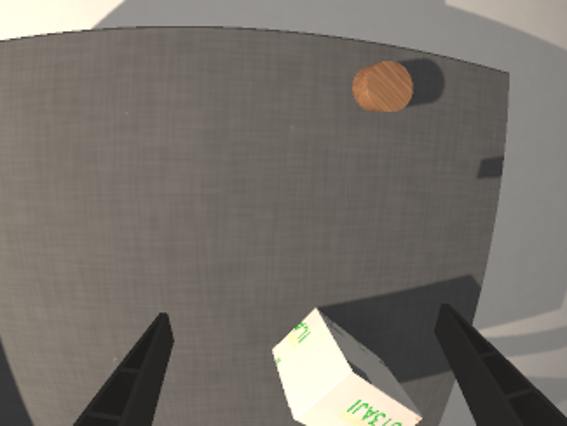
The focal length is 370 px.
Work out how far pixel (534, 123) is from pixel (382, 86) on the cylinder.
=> 52.5 in
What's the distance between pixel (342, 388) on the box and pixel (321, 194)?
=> 5.2 in
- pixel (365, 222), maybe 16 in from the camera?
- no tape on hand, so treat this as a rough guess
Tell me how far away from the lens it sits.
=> 10.8 in
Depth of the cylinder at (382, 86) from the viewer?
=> 8.8 in
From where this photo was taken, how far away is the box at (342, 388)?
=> 8.2 in
